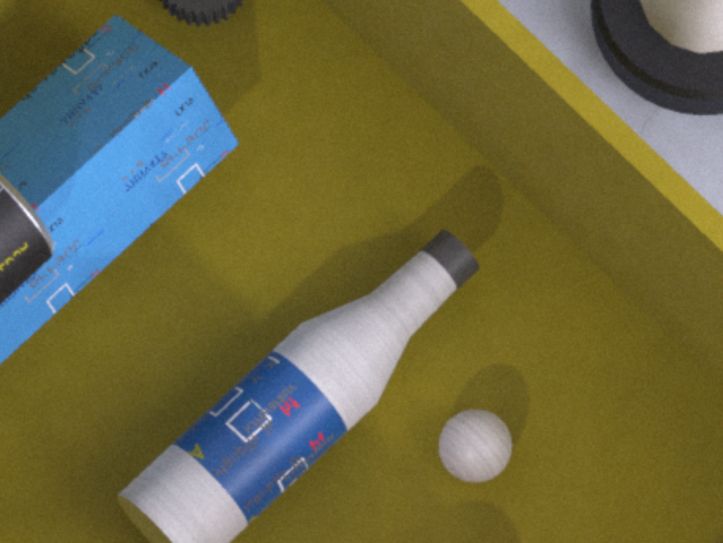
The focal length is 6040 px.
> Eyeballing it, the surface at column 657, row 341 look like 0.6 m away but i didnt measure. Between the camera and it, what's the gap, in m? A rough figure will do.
The camera is separated from the surface at column 657, row 341 by 3.3 m.
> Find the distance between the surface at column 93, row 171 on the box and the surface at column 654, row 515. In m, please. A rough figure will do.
As the crow flies, the surface at column 93, row 171 on the box to the surface at column 654, row 515 is 0.4 m.
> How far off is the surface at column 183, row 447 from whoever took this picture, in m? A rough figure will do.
Measured from the camera, the surface at column 183, row 447 is 3.3 m away.
